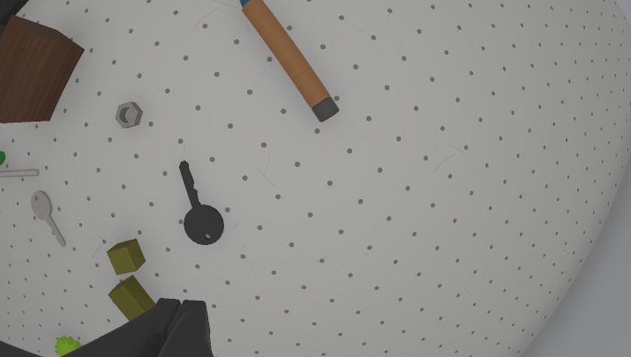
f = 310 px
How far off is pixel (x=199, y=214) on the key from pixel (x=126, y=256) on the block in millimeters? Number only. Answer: 62
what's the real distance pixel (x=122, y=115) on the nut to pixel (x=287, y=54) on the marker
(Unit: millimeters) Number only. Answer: 117
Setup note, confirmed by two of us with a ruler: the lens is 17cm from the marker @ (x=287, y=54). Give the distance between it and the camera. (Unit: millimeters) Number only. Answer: 170
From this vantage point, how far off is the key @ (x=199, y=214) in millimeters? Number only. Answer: 191
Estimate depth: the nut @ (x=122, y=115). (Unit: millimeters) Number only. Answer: 173
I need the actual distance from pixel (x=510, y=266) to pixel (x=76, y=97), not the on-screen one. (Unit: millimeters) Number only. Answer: 381
